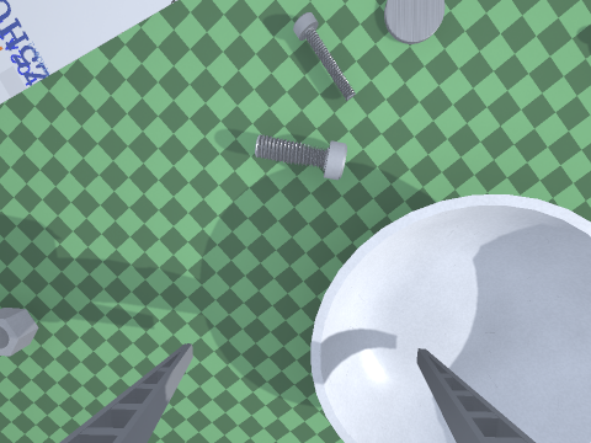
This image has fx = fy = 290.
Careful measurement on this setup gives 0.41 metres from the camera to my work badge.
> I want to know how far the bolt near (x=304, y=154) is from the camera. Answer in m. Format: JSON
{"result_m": 0.095}
